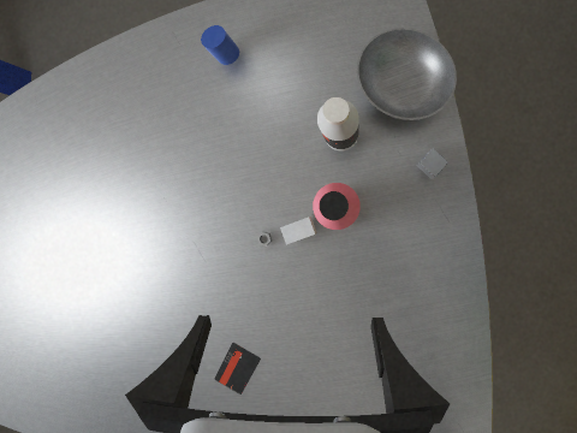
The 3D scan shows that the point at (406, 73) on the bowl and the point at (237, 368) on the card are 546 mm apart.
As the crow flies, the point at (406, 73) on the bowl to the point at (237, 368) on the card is 546 mm.
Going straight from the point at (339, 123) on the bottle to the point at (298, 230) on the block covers 176 mm.
